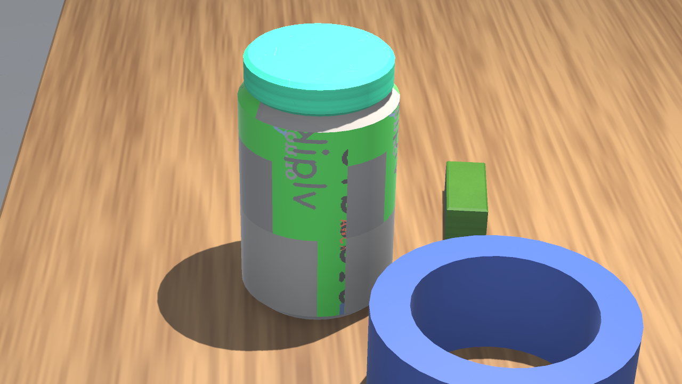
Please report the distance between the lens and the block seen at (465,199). 65.8cm
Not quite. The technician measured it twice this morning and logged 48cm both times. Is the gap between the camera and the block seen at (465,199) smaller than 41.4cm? no
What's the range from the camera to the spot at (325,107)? 39.8cm
